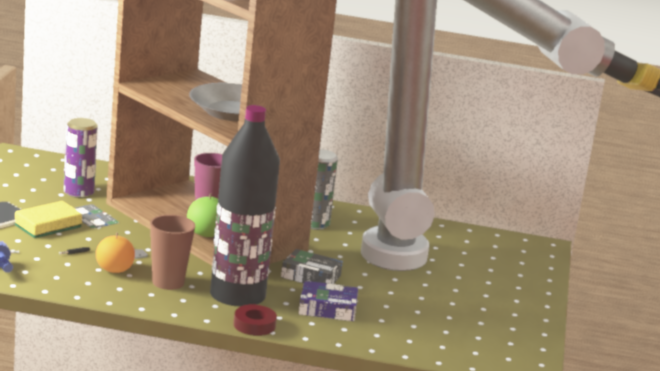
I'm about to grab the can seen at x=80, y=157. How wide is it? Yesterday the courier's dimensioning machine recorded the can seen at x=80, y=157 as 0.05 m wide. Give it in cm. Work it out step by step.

Real span ≈ 5.0 cm (from the question)
So the width is 5.0 cm.
